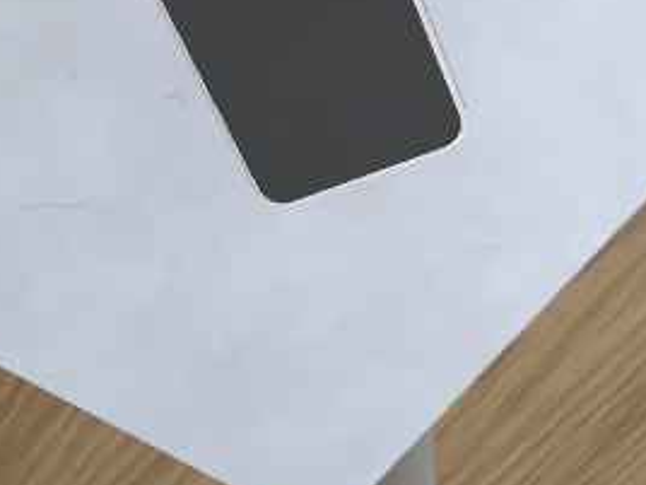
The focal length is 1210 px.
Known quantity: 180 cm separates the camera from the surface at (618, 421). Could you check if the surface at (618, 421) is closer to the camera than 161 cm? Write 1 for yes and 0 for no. 0
